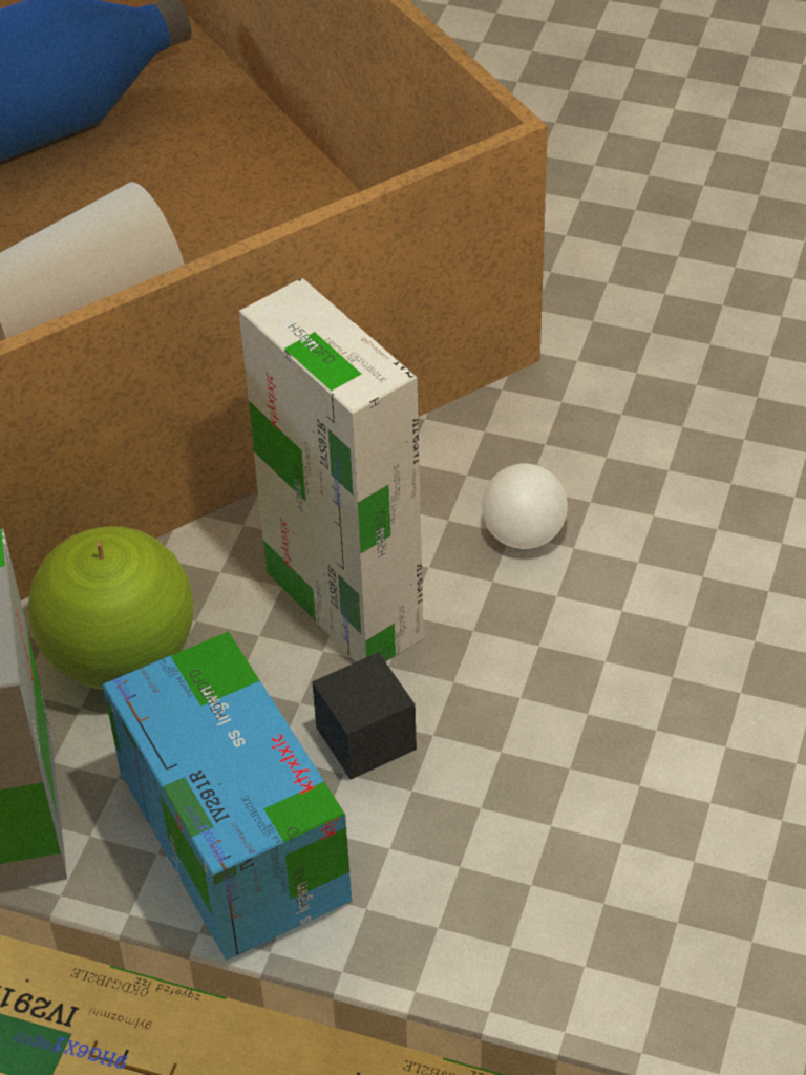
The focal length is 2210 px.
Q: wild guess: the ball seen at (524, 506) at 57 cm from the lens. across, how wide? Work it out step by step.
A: Distance ≈ 116.9 cm
Opposite edges: (482, 506), (567, 506)
Size in pixels = 567 - 482 = 85 px
True size = distance × size in pixels / focal length = 116.9 × 85 / 2210 = 4.5 cm
